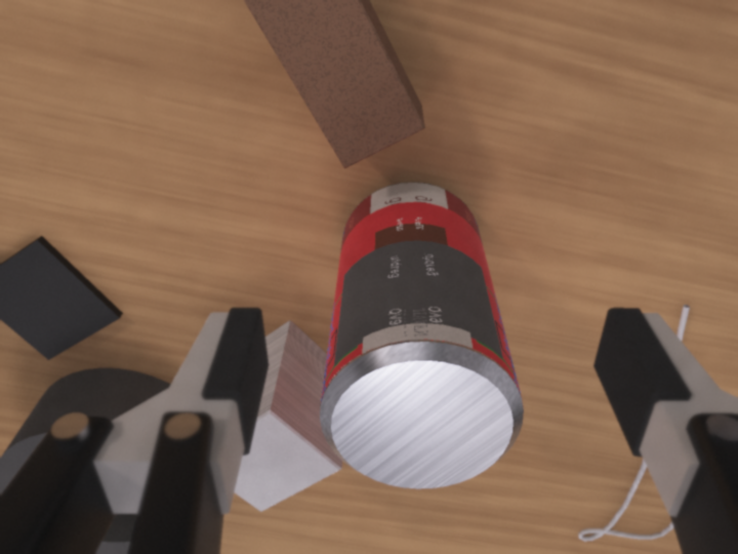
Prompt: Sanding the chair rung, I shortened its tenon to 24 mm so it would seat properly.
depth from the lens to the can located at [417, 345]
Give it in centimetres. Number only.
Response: 18

